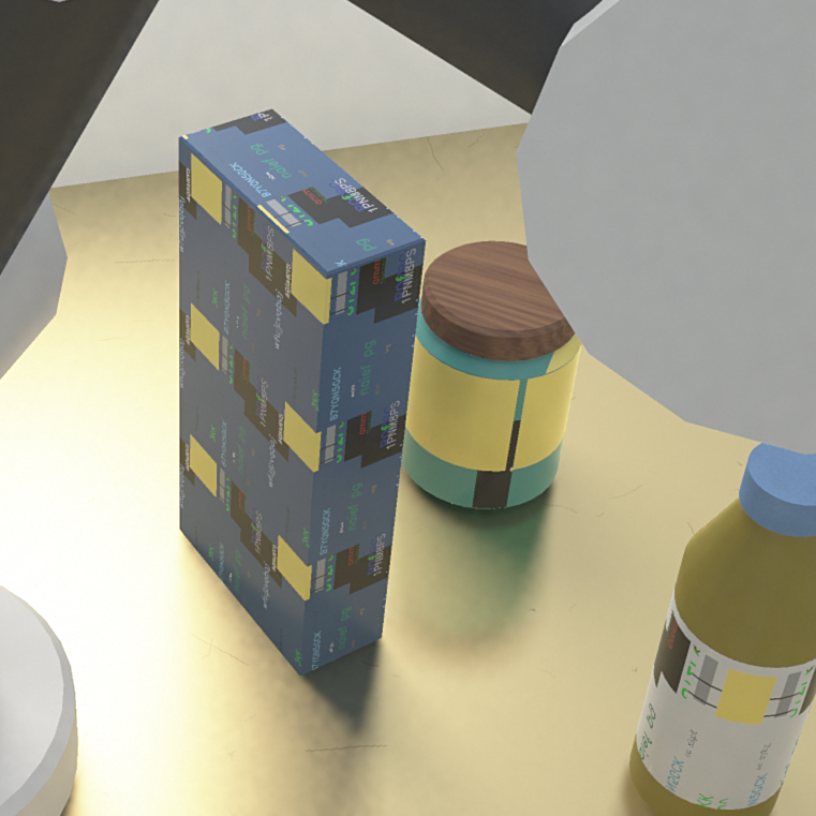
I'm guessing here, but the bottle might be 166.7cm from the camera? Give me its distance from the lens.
54.8cm
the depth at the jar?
67.3cm
